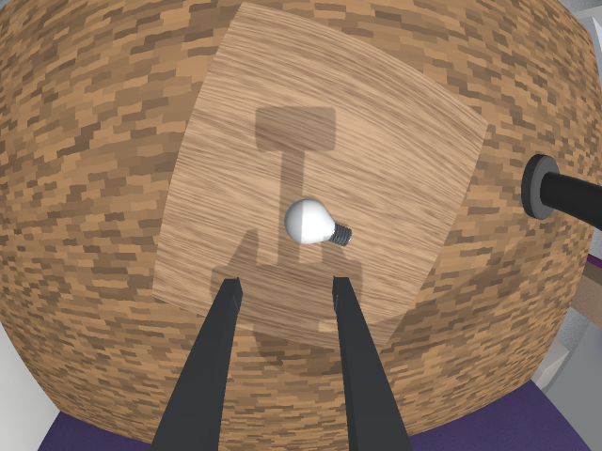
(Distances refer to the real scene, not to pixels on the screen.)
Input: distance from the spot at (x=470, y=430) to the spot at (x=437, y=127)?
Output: 65.1 centimeters.
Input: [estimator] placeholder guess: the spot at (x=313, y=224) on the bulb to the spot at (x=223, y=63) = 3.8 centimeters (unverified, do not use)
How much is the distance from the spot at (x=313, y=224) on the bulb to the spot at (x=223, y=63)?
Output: 16.1 centimeters.
